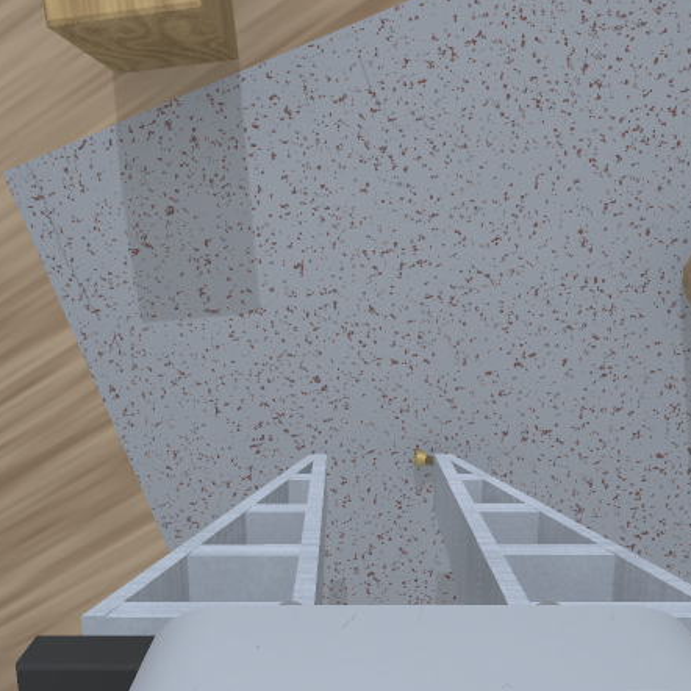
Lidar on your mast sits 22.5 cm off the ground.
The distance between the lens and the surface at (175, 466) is 17.1 cm.
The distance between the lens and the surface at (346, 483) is 16.9 cm.
